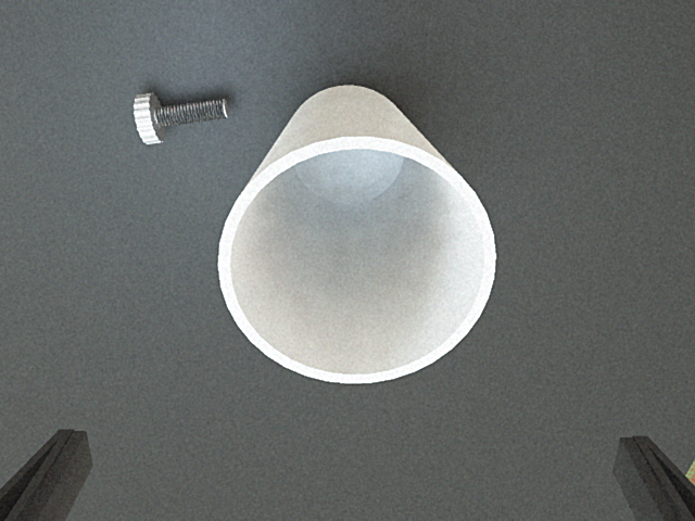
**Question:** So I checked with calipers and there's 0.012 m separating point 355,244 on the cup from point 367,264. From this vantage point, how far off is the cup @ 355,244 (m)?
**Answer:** 0.205

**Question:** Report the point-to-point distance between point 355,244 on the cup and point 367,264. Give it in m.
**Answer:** 0.012

